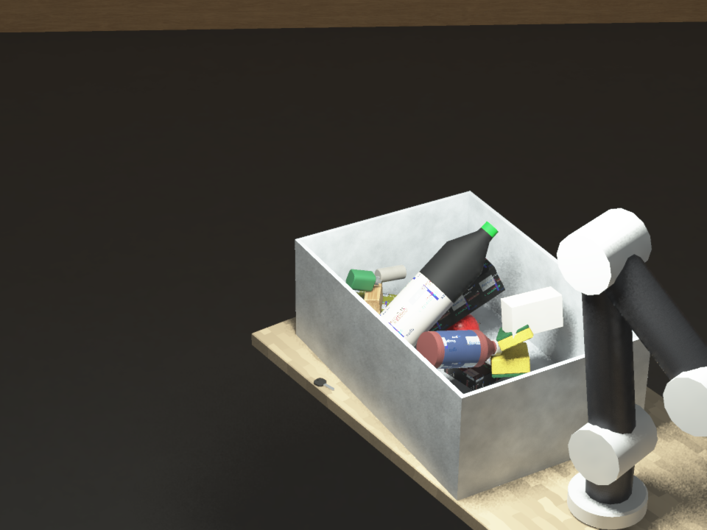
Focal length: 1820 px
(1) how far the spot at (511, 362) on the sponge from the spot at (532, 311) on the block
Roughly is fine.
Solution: 11cm
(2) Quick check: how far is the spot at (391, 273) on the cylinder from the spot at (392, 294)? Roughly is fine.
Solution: 18cm
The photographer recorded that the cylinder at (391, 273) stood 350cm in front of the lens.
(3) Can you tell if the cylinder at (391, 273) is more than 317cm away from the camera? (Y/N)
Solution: Y
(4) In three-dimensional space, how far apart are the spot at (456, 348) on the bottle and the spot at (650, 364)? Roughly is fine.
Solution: 172cm
